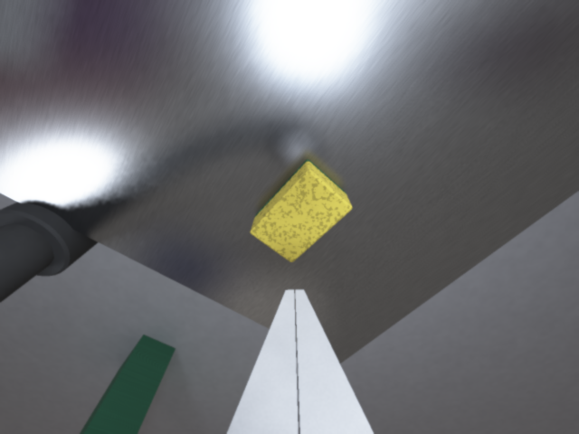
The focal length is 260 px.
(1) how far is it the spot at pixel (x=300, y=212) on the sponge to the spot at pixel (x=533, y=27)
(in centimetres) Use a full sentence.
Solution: Measured point to point, the spot at pixel (x=300, y=212) on the sponge and the spot at pixel (x=533, y=27) are 23.5 cm apart.
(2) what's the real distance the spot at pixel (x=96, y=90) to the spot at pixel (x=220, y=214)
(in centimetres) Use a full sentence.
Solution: The direct distance between the spot at pixel (x=96, y=90) and the spot at pixel (x=220, y=214) works out to 15.7 cm.
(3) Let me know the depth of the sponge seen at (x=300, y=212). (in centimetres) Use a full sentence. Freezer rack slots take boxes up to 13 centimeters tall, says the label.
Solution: The distance between the lens and the sponge seen at (x=300, y=212) is 24.2 cm.
